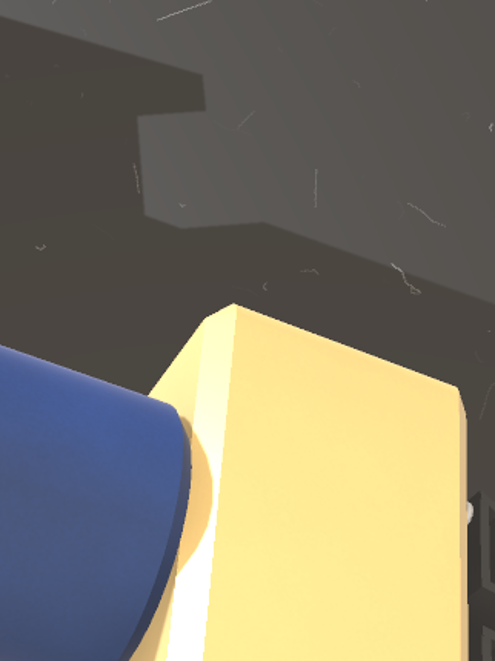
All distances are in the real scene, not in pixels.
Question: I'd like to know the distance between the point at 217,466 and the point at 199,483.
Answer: around 4 millimeters

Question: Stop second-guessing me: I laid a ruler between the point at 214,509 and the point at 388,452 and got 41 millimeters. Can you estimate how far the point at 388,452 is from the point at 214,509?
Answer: 41 millimeters

